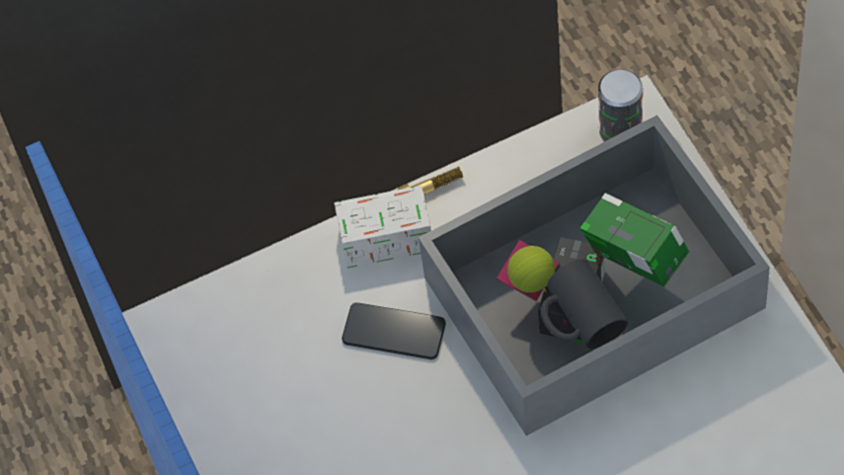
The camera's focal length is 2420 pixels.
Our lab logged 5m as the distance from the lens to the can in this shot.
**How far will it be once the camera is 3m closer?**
2m

